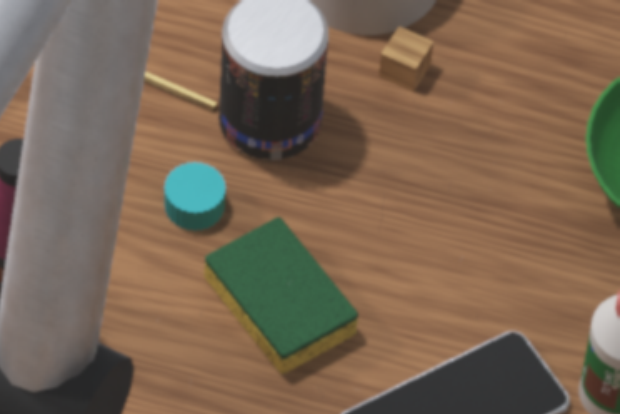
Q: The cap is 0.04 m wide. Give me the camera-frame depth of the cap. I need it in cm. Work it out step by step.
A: Physical size ≈ 4.0 cm (from the question)
Edges: (165, 194), (224, 198)
Size in the image = √((224 - 165)² + (198 - 194)²) = 59 px
Focal length ≈ 3870 px
Distance from the camera = focal length × physical size / size in the image = 3870 × 4.0 / 59 = 262.4 cm
